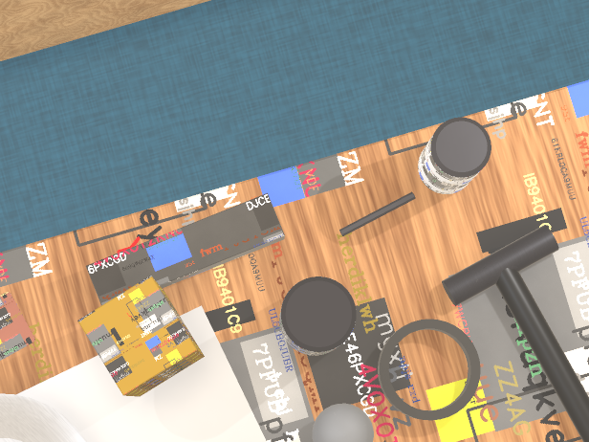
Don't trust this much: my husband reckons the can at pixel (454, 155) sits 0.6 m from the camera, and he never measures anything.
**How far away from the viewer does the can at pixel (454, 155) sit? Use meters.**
1.6

